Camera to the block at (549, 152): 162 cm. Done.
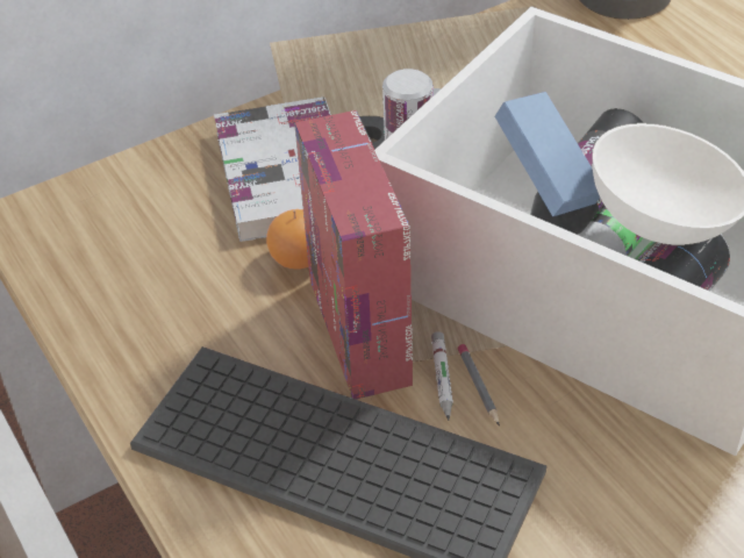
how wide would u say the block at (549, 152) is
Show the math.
Depth ≈ 162.0 cm (as stated)
Edges: (524, 167), (573, 139)
Size in the image = √((573 − 524)² + (167 − 139)²) = 56 px
Focal length ≈ 1250 px
True size = depth × size in the image ÷ focal length = 162.0 × 56 ÷ 1250 = 7.3 cm
